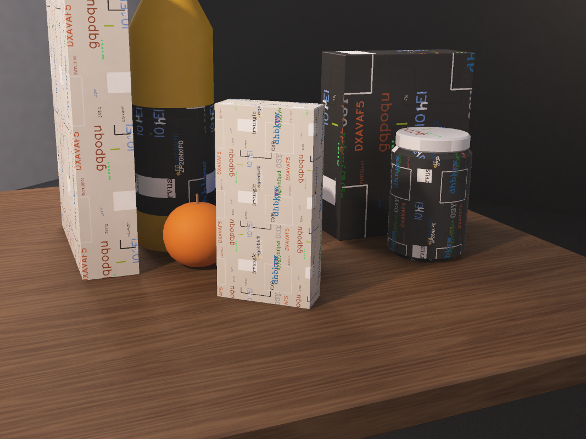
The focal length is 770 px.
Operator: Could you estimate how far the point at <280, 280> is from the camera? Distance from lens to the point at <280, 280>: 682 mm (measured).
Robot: The camera is 682 mm from the point at <280, 280>.
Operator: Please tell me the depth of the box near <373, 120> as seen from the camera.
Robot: It's 848 mm away.
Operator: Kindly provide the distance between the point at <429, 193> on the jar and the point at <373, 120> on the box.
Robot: Straight line: 118 mm.
